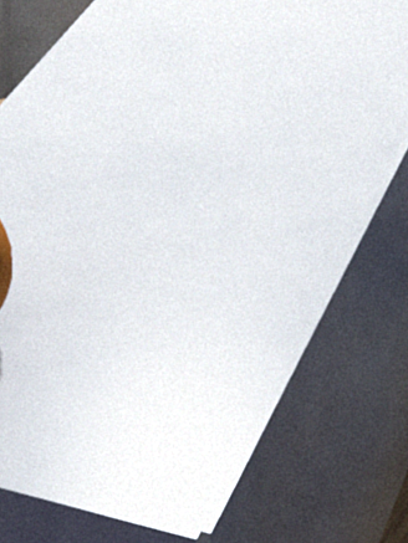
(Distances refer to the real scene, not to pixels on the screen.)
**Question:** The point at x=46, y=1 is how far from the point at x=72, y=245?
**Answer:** 0.369 m

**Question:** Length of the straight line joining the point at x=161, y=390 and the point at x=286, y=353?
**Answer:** 0.056 m

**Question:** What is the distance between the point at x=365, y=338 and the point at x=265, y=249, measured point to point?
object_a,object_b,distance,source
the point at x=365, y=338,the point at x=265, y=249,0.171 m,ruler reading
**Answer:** 0.171 m

